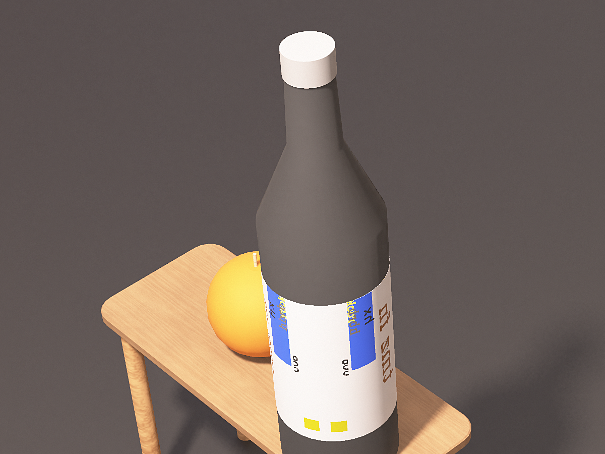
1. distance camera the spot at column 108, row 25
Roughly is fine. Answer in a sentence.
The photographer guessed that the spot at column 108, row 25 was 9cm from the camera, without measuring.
The distance from the camera to the spot at column 108, row 25 is 187cm.
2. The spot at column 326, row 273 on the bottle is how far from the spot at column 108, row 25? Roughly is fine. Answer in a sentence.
The straight-line distance between the spot at column 326, row 273 on the bottle and the spot at column 108, row 25 is 96cm.
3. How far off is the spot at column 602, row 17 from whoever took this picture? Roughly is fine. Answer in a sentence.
The distance between the lens and the spot at column 602, row 17 is 181cm.
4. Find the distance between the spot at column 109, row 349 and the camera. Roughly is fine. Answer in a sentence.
The z-distance from the camera to the spot at column 109, row 349 is 146cm.
